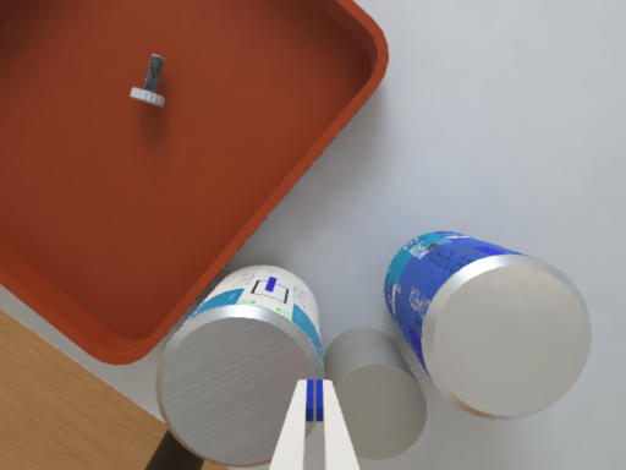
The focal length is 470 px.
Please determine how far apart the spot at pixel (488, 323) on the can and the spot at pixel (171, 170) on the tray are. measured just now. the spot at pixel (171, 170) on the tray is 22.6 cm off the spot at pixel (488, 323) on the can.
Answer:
22.6 cm
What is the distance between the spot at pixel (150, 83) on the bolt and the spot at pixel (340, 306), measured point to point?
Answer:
19.8 cm
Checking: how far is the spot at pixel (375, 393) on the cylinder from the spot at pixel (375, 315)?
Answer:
7.7 cm
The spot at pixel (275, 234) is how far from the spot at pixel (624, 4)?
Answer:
28.6 cm
